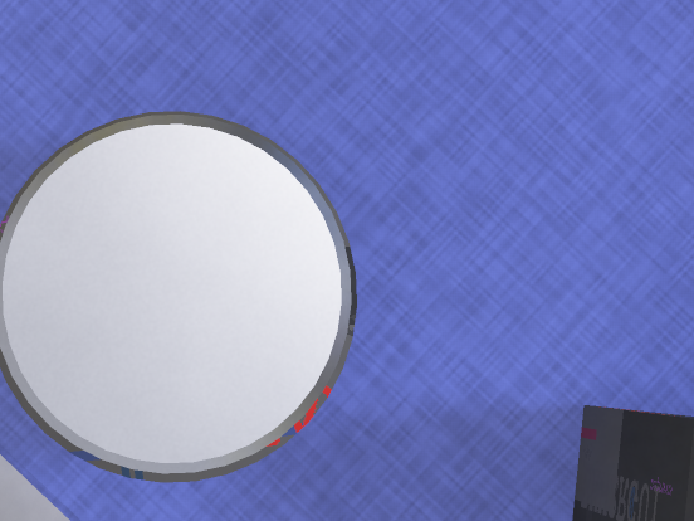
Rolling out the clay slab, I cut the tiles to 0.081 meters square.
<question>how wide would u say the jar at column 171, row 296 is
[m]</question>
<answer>0.068 meters</answer>
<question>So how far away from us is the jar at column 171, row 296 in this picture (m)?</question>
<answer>0.351 meters</answer>
